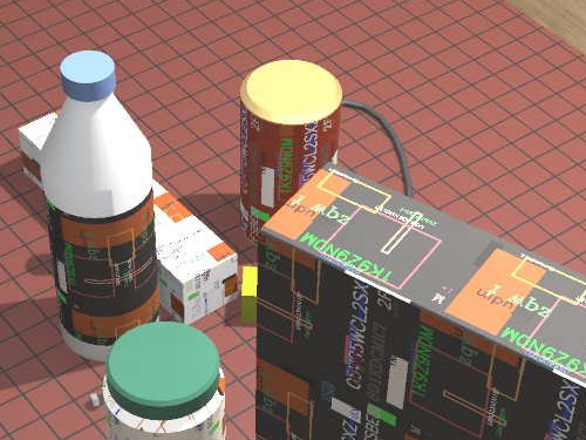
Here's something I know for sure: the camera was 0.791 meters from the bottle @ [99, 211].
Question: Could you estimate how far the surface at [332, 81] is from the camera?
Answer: The depth is 0.89 meters.

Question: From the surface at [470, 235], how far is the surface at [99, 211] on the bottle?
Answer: 0.274 meters

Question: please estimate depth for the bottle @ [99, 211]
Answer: It's 0.791 meters away.

